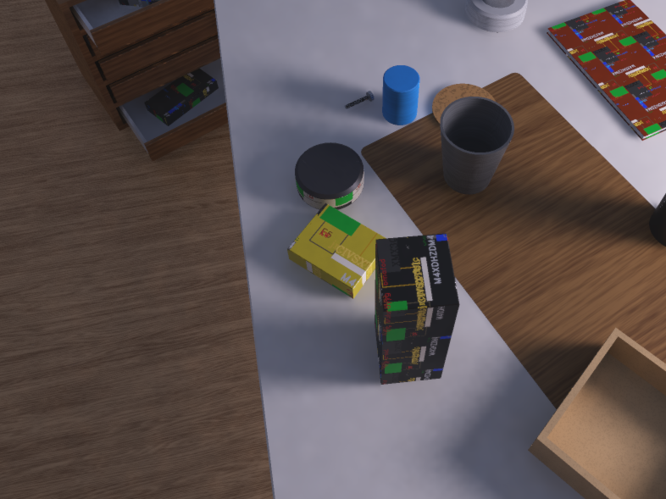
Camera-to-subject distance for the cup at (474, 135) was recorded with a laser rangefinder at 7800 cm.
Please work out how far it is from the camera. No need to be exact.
I think there's been a mix-up: it looks like 88 cm, not 7800 cm.
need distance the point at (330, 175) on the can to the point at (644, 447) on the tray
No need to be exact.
45 cm
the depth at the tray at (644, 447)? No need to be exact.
70 cm
